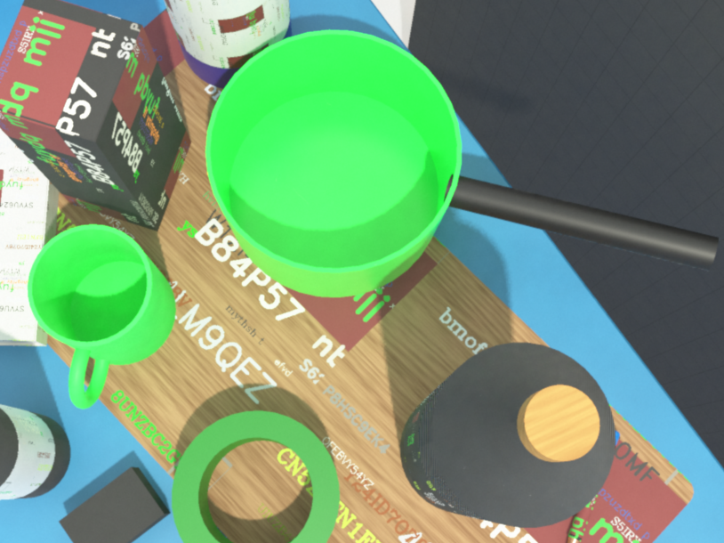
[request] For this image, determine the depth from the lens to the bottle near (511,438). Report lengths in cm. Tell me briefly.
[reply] Around 40.6cm.
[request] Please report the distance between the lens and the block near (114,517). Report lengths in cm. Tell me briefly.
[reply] It's roughly 64.3cm from the lens.
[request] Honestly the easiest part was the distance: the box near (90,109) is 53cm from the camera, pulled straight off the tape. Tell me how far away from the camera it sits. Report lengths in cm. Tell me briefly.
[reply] 53cm, as you mentioned.
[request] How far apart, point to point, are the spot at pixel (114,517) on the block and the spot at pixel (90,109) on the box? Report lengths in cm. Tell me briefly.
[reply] Straight line: 28.2cm.
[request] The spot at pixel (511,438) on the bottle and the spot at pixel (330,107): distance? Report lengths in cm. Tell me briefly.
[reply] 39.4cm
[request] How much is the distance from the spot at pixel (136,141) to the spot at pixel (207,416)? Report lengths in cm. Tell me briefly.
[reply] It comes to 20.8cm.
